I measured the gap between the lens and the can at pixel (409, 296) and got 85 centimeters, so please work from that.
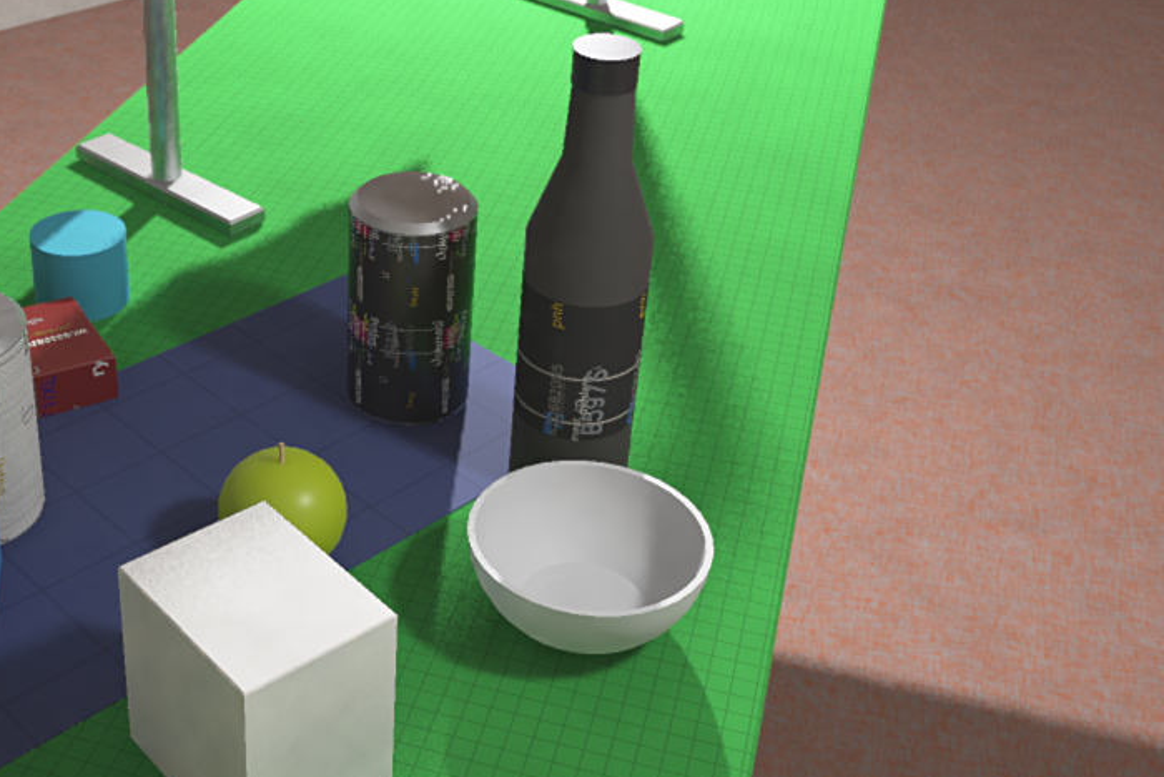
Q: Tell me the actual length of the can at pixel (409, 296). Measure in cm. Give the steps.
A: Distance = 85.0 cm (your figure)
Edges: (404, 425), (415, 172)
Apparent size = √((415 - 404)² + (425 - 172)²) = 253 px
Focal length ≈ 1640 px
Real size = distance · apparent size / focal length = 85.0 · 253 / 1640 = 13.1 cm
